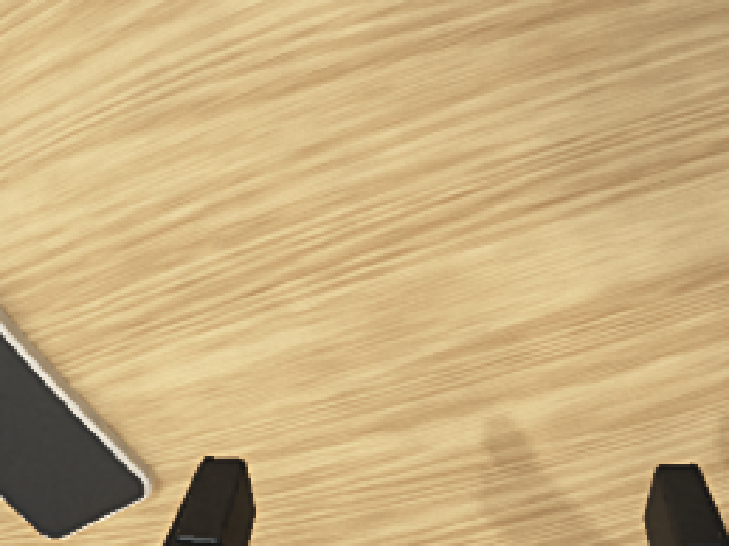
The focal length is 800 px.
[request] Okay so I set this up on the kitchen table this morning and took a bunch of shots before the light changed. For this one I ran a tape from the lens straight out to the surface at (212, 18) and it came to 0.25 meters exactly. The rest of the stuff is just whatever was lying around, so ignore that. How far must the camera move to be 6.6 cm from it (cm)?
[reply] 18.4
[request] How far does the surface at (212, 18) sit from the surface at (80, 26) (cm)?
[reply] 4.8
